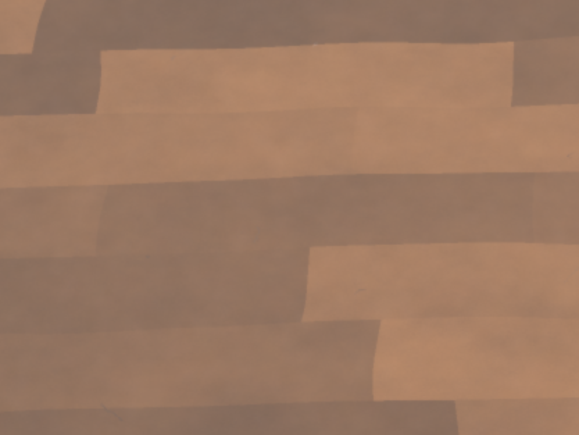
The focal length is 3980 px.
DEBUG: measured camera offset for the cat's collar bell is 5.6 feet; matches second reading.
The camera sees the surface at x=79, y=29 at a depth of 5.8 feet.
